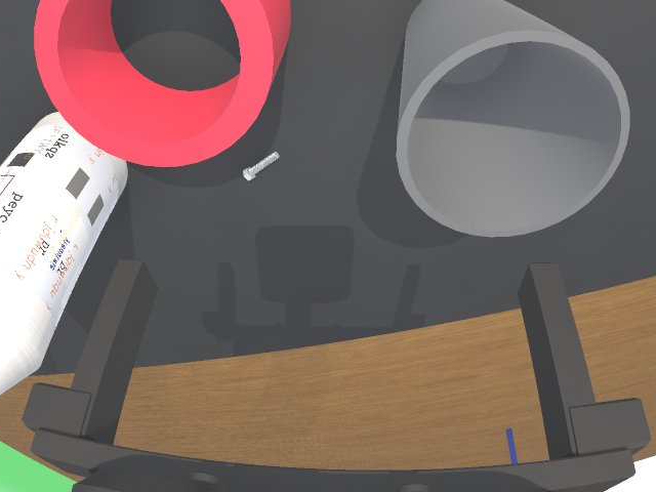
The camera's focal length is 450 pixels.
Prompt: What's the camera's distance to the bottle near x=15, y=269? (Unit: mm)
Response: Approx. 154 millimeters

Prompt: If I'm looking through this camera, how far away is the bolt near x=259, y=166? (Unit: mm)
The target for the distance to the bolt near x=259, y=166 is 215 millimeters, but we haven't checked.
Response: Approx. 235 millimeters

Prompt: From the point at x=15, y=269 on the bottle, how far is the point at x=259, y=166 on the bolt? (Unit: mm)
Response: Approx. 132 millimeters

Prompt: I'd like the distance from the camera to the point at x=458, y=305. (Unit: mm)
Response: Approx. 322 millimeters

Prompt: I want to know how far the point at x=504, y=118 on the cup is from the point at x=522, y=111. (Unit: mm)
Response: Approx. 8 millimeters

